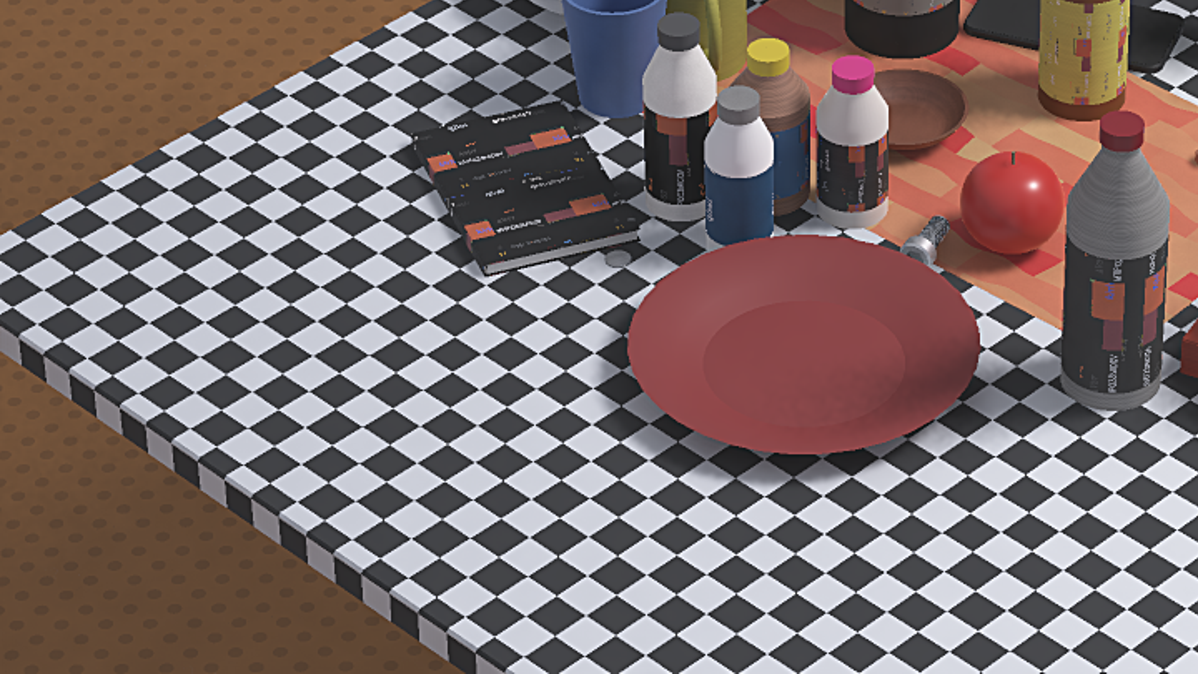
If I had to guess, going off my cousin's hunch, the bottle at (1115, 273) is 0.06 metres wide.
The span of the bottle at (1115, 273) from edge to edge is 0.07 metres.
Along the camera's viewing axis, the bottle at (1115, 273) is 3.27 metres out.
